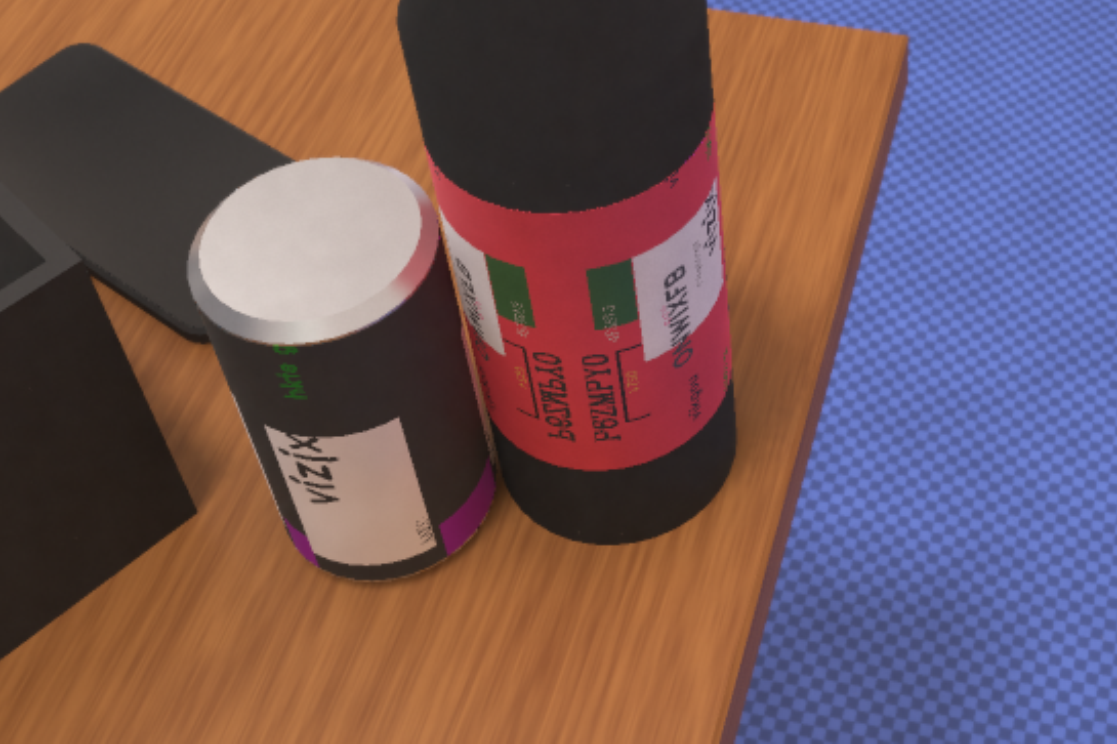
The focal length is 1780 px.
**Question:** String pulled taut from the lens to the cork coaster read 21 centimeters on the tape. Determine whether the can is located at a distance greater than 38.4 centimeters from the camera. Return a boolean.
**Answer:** True

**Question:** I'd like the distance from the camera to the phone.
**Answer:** 64.8 centimeters

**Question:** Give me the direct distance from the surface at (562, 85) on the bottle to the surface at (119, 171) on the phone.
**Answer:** 30.7 centimeters

